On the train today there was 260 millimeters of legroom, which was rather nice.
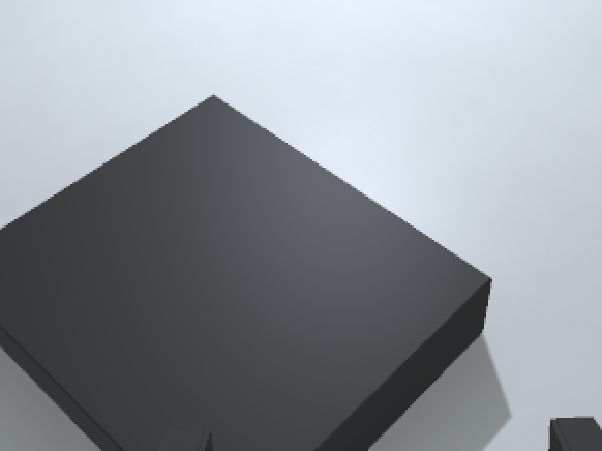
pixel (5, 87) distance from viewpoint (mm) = 465
